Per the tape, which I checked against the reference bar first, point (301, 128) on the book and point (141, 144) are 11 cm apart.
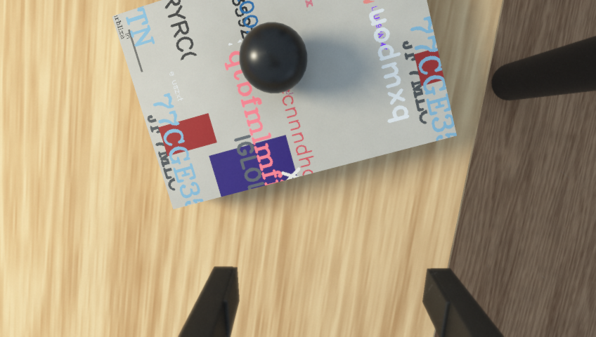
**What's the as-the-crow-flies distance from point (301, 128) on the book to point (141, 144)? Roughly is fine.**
Going straight from point (301, 128) on the book to point (141, 144) covers 11 cm.

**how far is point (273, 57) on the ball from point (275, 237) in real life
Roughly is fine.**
The Euclidean distance from point (273, 57) on the ball to point (275, 237) measures 12 cm.

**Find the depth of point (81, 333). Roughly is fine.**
Point (81, 333) has a depth from the camera of 25 cm.

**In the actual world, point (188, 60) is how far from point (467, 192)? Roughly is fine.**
A straight line from point (188, 60) to point (467, 192) would be 68 cm long.

